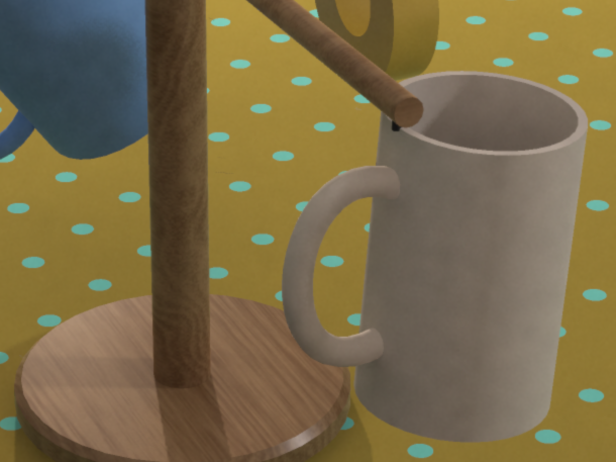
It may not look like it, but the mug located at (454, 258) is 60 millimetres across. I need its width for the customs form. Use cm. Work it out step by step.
True span = 6.0 cm (as stated)
So the width is 6.0 cm.
